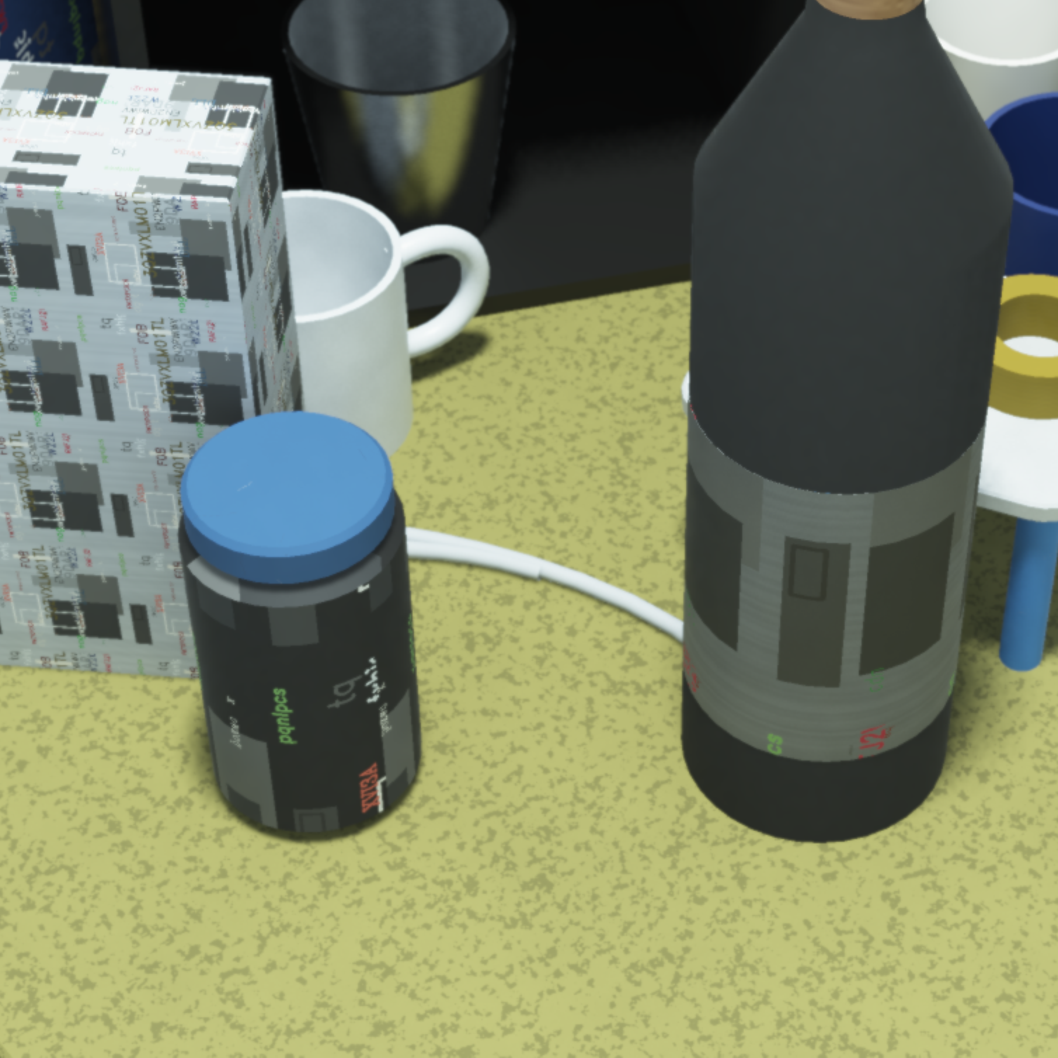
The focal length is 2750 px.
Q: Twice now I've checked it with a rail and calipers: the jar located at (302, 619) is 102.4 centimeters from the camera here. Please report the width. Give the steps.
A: Depth ≈ 102.4 cm (from the question)
Edges: (193, 637), (411, 606)
Apparent span = √((411 - 193)² + (637 - 606)²) = 220 px
Actual span = depth × apparent span / focal length = 102.4 × 220 / 2750 = 8.2 cm
